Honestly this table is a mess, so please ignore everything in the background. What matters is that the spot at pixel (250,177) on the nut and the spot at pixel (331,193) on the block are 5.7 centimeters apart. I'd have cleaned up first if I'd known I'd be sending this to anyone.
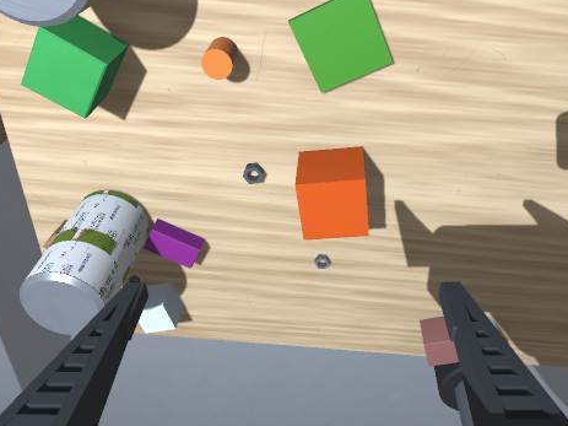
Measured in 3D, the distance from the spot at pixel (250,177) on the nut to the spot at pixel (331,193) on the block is 5.7 centimeters.
